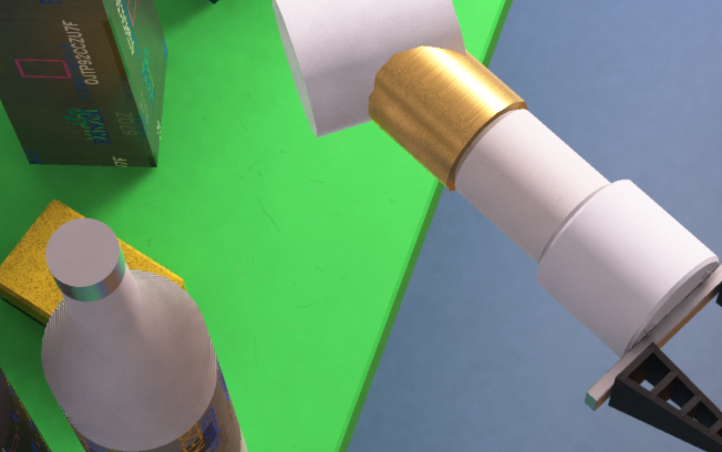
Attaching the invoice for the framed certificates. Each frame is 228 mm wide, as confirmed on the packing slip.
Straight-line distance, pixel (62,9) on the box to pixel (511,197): 284 mm.
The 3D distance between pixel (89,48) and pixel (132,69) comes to 46 mm.
